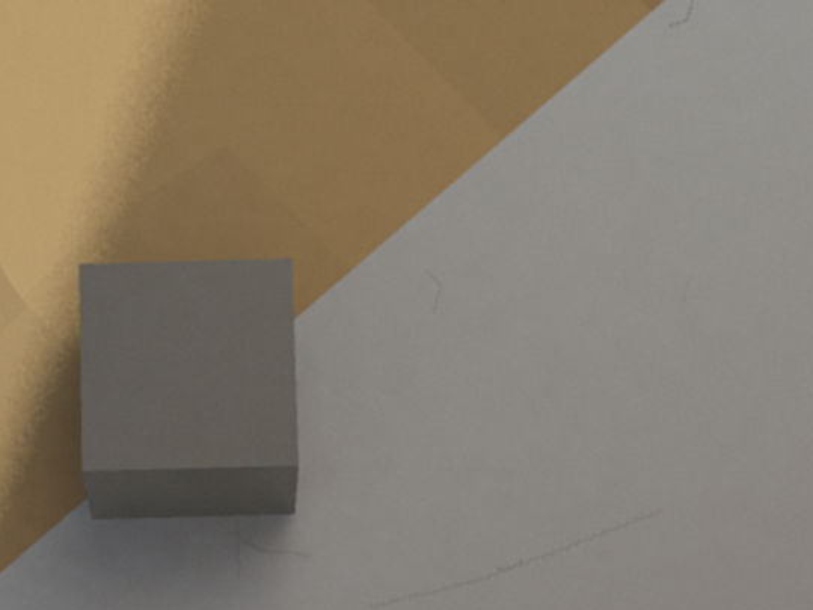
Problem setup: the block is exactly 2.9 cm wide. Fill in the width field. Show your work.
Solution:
Real span ≈ 2.9 cm (as stated)
There's nothing to calculate: the width is 2.9 cm.
